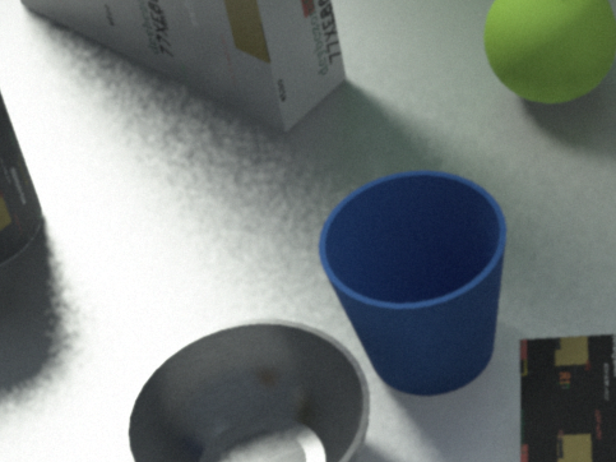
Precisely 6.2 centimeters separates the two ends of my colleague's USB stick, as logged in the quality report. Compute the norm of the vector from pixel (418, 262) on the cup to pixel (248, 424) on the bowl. 11.4 centimeters
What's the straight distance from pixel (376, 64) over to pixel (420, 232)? 18.4 centimeters
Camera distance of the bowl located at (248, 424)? 99 centimeters
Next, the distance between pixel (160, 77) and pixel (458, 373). 29.8 centimeters
